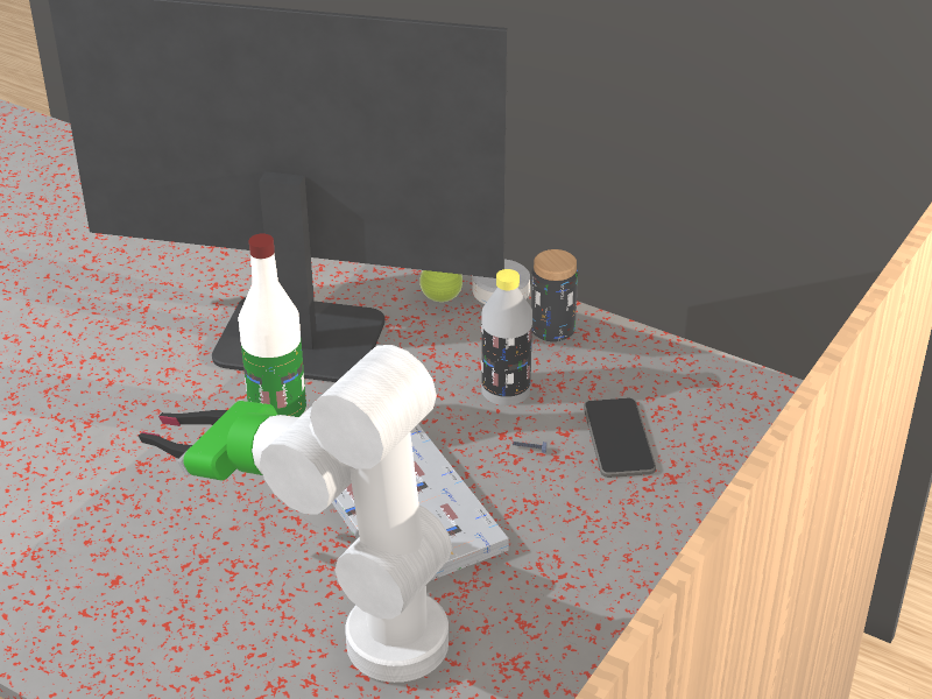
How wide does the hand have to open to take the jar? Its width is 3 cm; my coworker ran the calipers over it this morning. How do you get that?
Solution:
Actual span = 3.0 cm (your figure)
Answer: 3.0 cm
